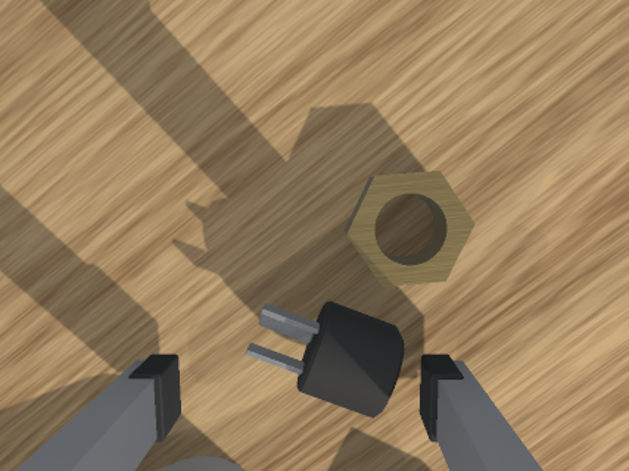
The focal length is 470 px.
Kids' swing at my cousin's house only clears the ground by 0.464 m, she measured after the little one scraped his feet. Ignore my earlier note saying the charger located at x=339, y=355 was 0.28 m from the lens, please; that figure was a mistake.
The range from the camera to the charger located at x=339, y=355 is 0.123 m.
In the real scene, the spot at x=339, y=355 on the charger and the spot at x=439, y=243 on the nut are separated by 0.045 m, point to point.
